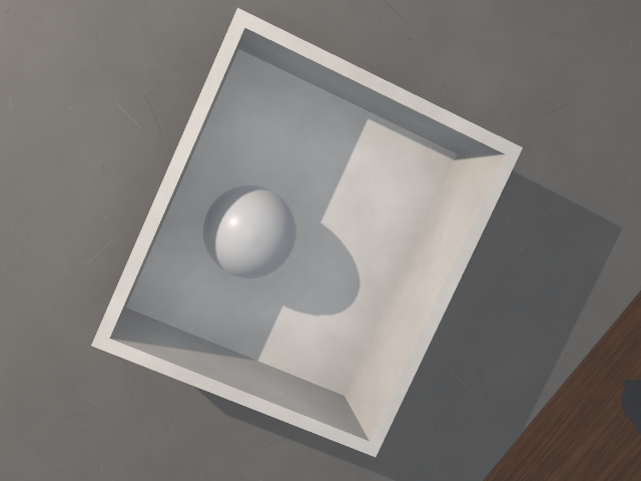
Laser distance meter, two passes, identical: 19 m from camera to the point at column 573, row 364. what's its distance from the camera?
That 19 m doesn't fit this picture. I'd estimate 19.2 inches.

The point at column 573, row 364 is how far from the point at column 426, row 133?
about 8 inches

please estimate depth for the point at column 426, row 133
about 16.7 inches

